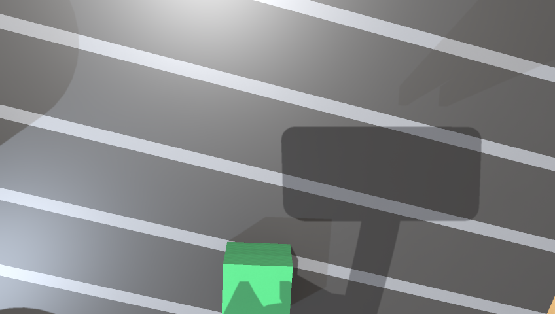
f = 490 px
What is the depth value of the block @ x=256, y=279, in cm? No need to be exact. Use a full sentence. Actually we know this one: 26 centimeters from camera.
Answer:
The distance from the camera to the block @ x=256, y=279 is 26 centimeters.
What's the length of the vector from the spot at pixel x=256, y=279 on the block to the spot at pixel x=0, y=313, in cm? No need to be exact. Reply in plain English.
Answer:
Straight-line distance, the spot at pixel x=256, y=279 on the block to the spot at pixel x=0, y=313: 16 centimeters.
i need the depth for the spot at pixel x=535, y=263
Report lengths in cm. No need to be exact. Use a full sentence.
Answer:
In camera coordinates, the spot at pixel x=535, y=263 has a depth of 29 centimeters.
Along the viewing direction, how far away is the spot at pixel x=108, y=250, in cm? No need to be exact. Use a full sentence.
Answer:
The spot at pixel x=108, y=250 sits 28 centimeters from the camera.
